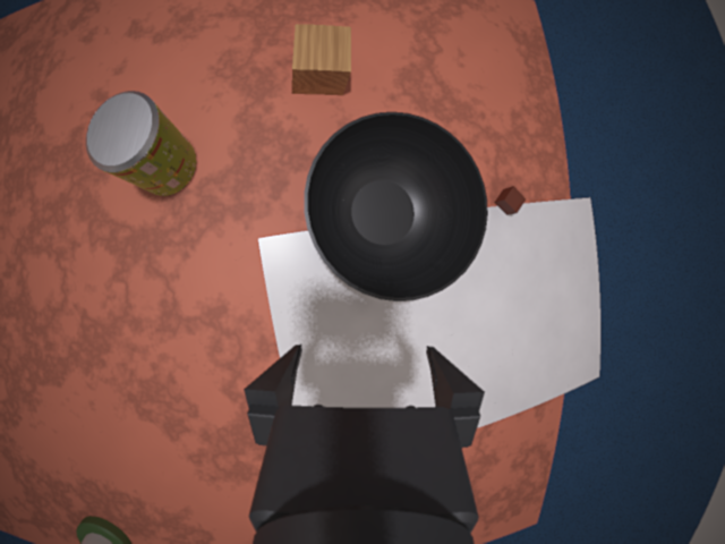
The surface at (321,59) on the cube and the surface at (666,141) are 238.8 cm apart.
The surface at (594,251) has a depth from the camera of 43.1 cm.
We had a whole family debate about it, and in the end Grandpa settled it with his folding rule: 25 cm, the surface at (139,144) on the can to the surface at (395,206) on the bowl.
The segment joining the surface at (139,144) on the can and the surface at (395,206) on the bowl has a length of 25 cm.
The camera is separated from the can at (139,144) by 20.6 cm.
